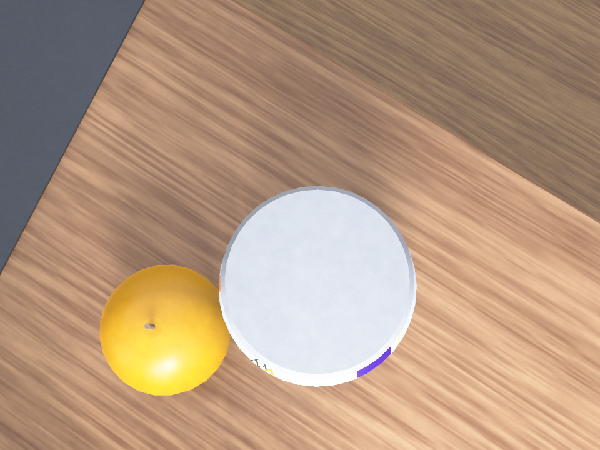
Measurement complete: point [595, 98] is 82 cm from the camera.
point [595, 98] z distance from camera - 82 cm
